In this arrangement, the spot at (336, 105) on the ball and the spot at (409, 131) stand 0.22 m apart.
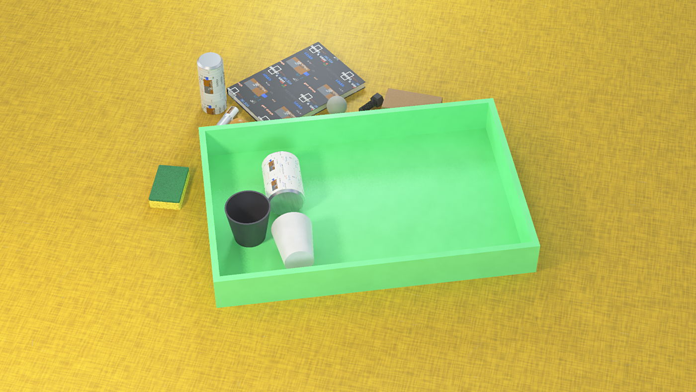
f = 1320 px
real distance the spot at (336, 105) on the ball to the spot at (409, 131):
0.22 m
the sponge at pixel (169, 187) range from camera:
3.54 m
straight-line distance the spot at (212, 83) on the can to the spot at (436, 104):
0.63 m
